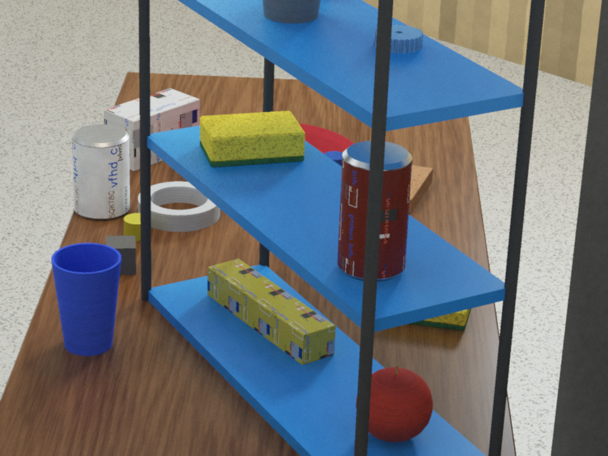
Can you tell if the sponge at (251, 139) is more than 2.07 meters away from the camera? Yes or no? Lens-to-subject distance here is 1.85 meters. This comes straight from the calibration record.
No.
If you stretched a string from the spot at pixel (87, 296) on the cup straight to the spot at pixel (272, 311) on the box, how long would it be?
0.21 meters.
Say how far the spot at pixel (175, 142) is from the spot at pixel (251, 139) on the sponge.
0.11 meters.
